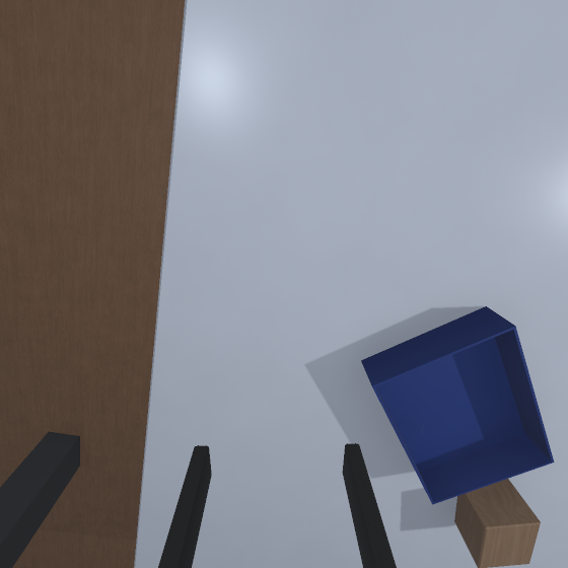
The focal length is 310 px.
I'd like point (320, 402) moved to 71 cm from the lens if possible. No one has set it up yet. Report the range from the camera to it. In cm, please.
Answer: 31 cm
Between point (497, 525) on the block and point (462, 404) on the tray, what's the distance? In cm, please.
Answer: 12 cm
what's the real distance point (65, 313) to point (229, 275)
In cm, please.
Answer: 129 cm
